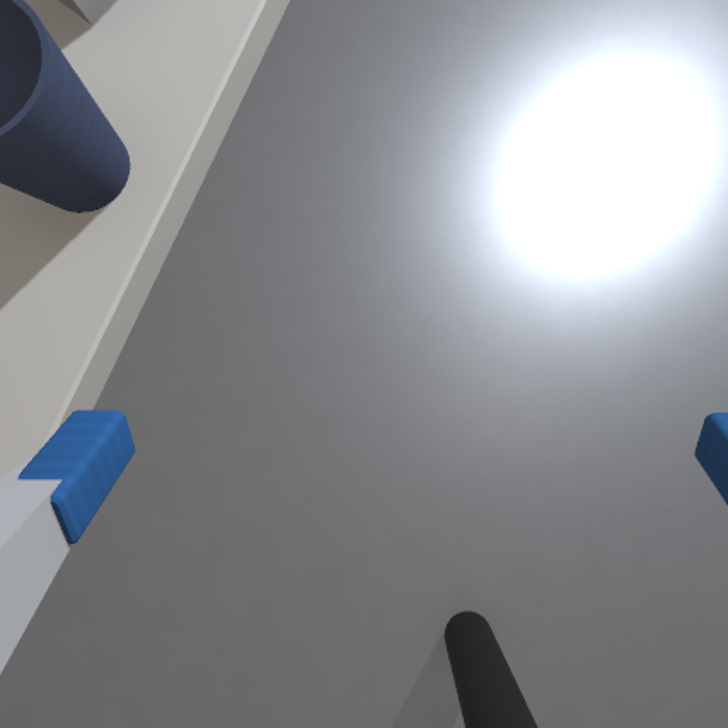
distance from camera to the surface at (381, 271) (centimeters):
115.8
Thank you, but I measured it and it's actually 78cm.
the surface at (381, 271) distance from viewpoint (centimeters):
78
